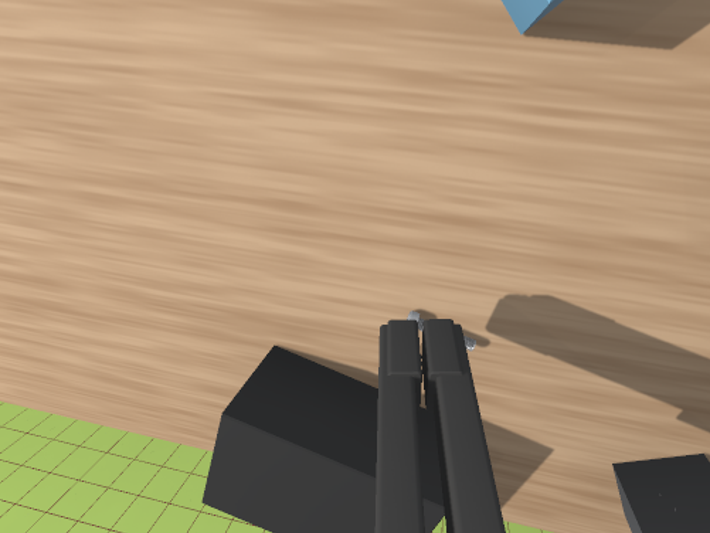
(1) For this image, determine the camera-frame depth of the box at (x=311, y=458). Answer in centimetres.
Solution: 15.6 centimetres
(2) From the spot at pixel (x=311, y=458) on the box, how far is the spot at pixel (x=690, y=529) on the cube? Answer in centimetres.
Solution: 16.4 centimetres
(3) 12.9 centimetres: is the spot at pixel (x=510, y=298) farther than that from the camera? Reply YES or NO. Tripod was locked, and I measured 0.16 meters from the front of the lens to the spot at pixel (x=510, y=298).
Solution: YES
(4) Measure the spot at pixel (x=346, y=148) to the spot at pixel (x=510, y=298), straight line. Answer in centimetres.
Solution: 9.6 centimetres
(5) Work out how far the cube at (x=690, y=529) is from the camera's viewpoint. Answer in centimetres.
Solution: 14.1 centimetres
